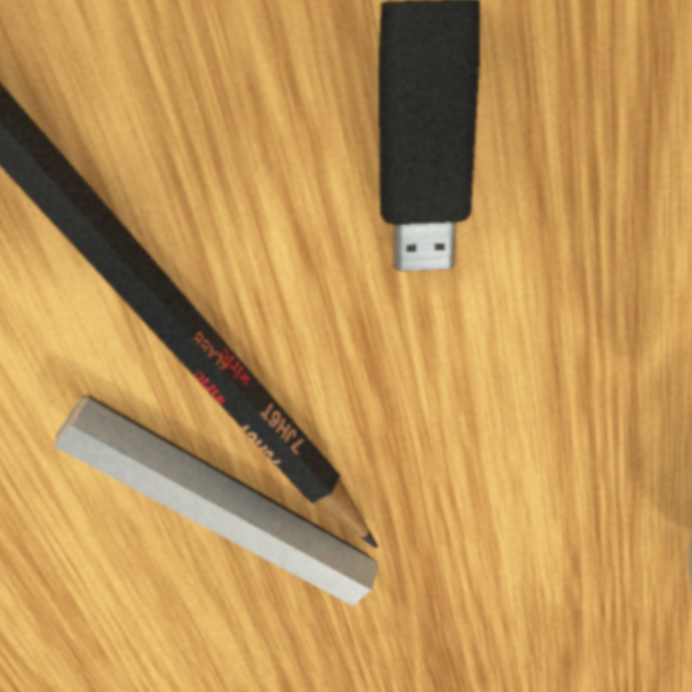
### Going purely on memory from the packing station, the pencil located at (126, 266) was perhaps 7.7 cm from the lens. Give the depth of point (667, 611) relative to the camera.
13.3 cm

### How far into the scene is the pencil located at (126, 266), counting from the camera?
8.8 cm

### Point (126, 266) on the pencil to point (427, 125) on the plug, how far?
4 cm

